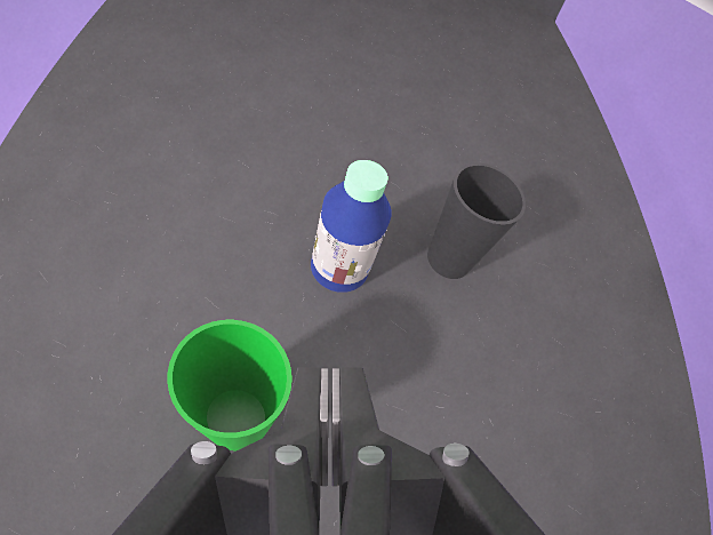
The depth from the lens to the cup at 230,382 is 0.357 m.
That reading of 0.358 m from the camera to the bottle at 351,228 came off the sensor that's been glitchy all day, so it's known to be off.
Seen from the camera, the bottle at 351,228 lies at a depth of 0.363 m.
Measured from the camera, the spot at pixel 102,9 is 0.62 m away.
